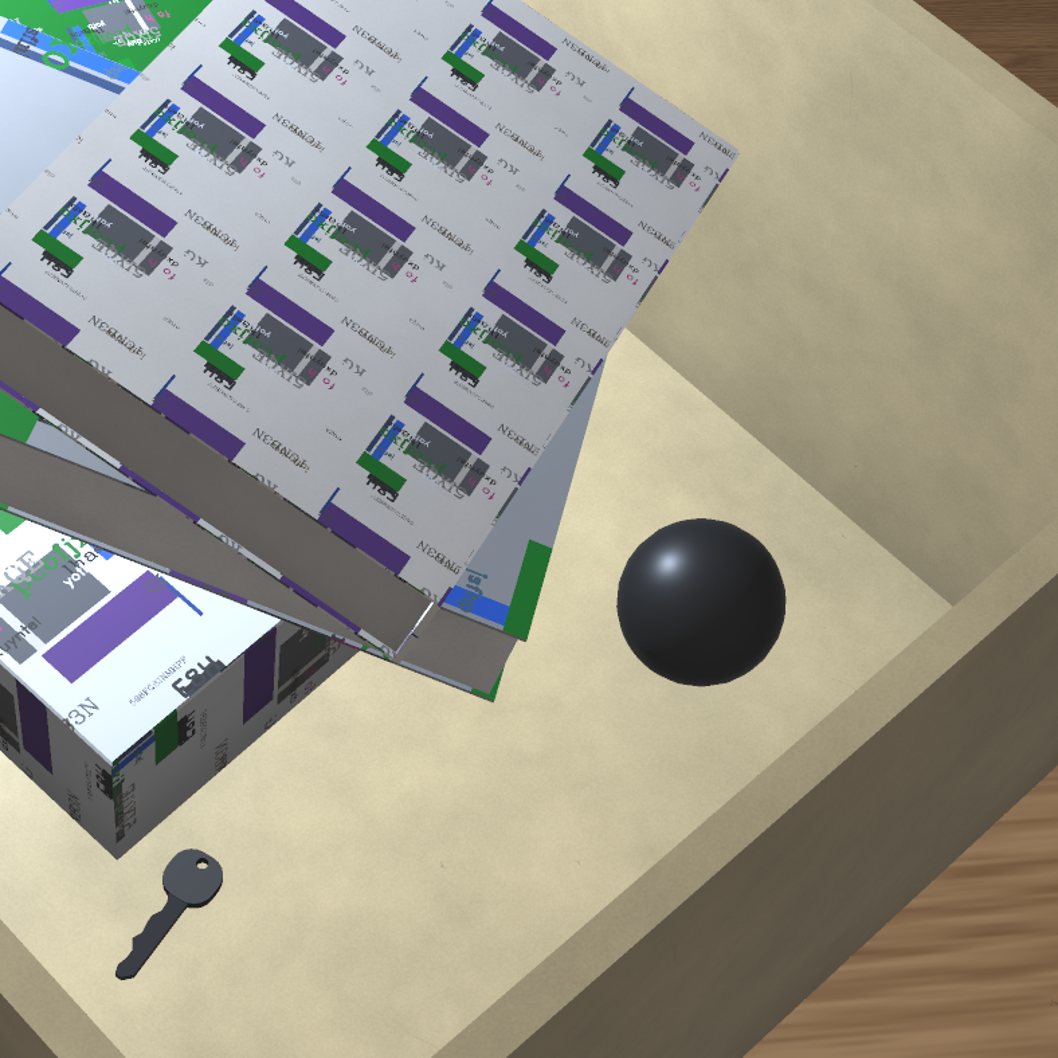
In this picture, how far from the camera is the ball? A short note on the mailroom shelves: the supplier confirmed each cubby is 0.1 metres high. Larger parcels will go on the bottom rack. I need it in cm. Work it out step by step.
Real size: about 5.5 cm
Edges: (616, 602), (784, 602)
Size in the image = 784 - 616 = 168 px
Focal length: about 2620 px
Depth = focal length * real size / size in the image = 2620 * 5.5 / 168 = 85.8 cm
